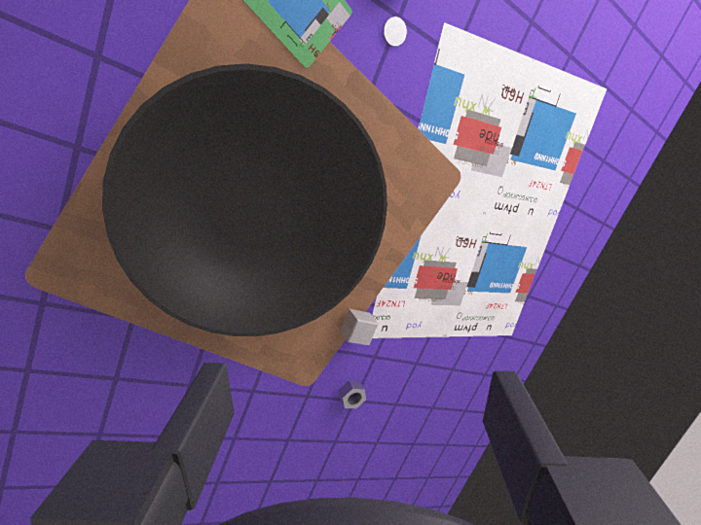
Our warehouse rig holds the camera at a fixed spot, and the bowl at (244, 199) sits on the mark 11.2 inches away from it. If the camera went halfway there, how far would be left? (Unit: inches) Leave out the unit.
5.6
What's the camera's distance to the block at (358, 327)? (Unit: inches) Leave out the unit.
13.6
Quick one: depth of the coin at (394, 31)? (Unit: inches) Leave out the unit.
11.1
